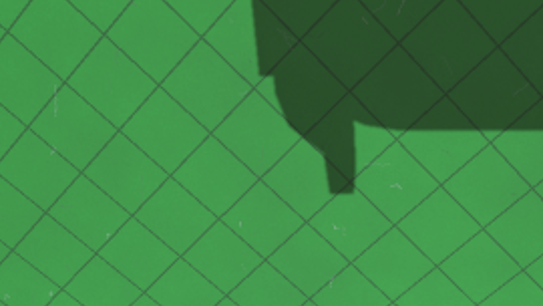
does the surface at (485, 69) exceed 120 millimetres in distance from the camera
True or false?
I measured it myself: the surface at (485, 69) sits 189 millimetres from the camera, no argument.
true

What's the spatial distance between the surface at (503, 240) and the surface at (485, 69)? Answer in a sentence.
The Euclidean distance from the surface at (503, 240) to the surface at (485, 69) measures 59 millimetres.

